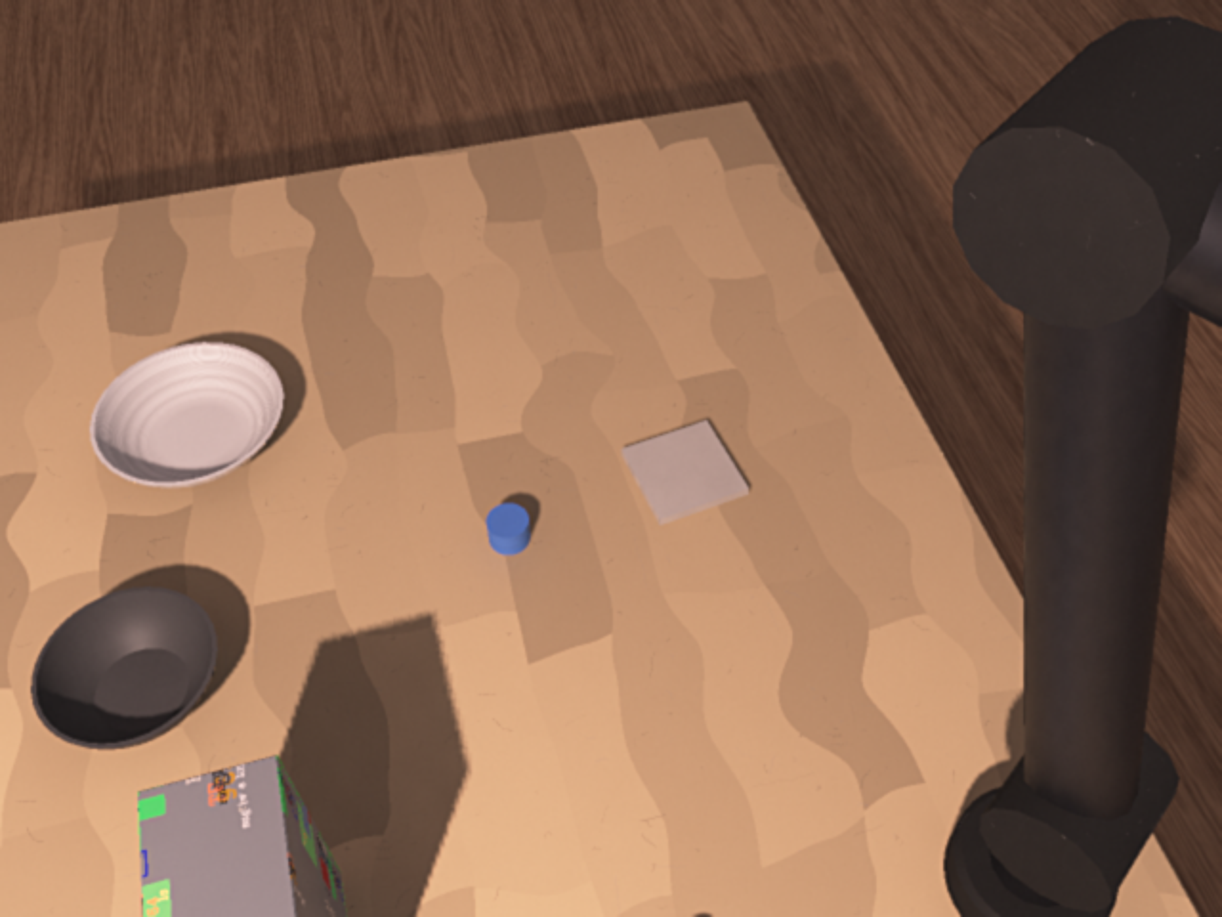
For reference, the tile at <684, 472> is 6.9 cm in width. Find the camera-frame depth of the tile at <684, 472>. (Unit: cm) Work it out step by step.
True size = 6.9 cm, as given
Edge pixels: (641, 487), (727, 456)
Size in the image = √((727 - 641)² + (487 - 456)²) = 91 px
Focal length ≈ 1180 px
Depth = focal length · true size / size in the image = 1180 · 6.9 / 91 = 89.5 cm
